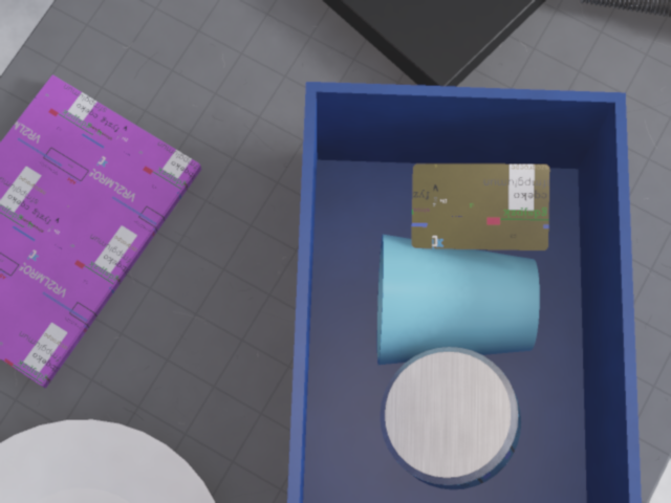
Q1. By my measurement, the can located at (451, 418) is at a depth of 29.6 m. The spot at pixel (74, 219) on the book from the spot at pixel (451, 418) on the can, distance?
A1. approx. 11.8 inches

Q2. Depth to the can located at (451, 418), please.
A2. It looks closer to 29.6 inches, so I'd double-check that 29.6 m.

